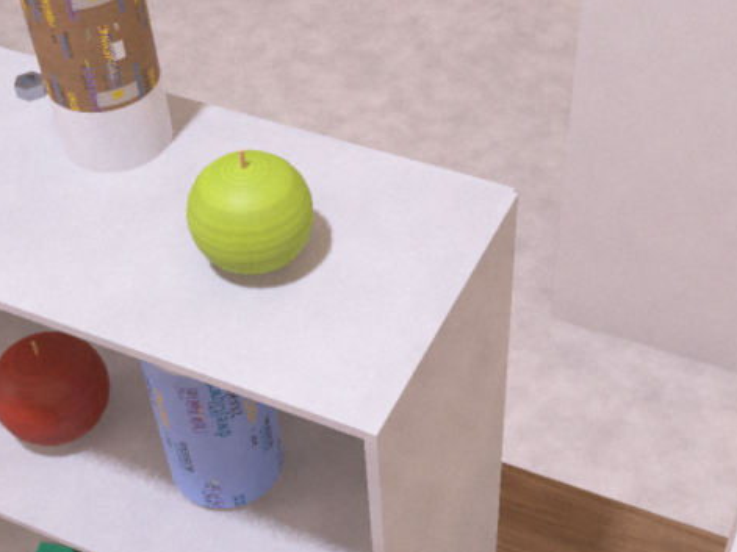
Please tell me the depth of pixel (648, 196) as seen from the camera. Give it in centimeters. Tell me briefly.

204.8cm from the camera.

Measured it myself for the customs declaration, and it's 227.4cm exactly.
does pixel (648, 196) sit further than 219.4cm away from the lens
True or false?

True

